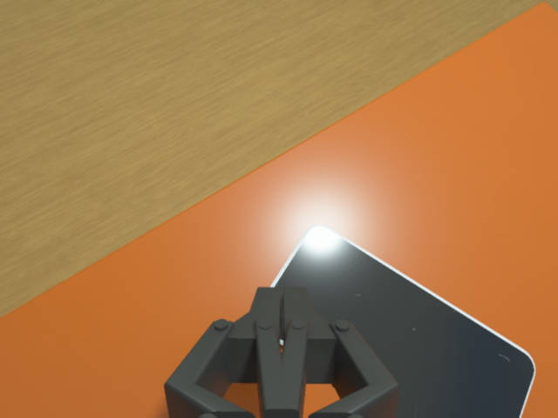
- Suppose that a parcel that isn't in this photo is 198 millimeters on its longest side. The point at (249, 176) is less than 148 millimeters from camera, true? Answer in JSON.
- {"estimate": false}
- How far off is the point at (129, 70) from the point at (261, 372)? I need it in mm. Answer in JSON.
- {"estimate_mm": 1138}
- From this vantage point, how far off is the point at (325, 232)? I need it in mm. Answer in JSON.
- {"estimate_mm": 202}
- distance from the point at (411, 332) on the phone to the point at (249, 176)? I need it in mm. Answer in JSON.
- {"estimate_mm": 141}
